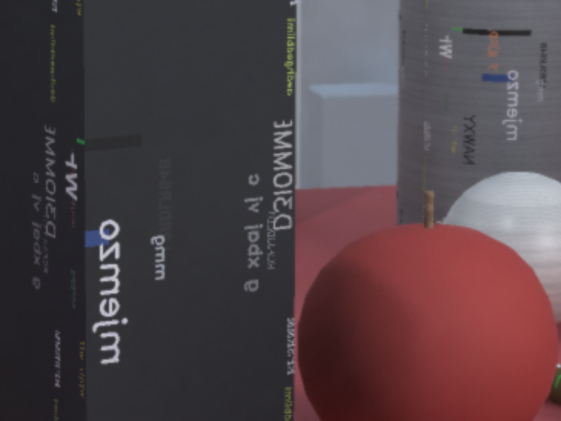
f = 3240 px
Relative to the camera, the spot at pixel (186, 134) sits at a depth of 0.802 m.
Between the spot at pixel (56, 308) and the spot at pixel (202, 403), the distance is 0.044 m.
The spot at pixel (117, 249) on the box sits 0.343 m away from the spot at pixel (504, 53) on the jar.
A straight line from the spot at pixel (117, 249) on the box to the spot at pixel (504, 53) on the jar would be 0.343 m long.
